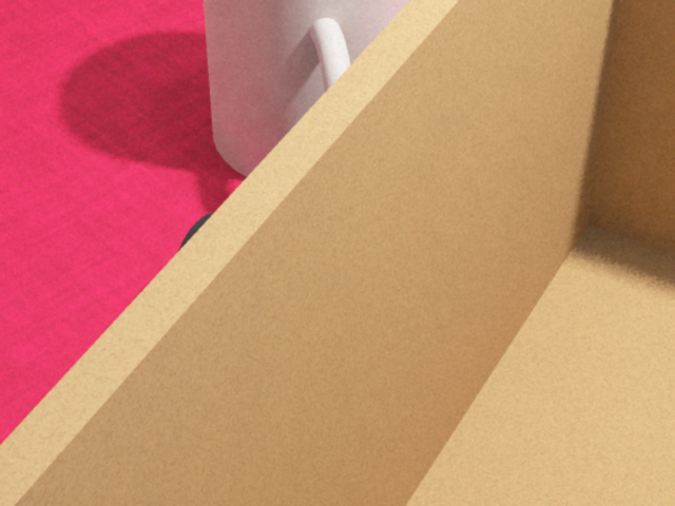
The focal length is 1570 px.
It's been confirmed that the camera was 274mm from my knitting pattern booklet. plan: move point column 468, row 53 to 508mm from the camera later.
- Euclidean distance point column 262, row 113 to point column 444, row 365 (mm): 145
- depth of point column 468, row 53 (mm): 382
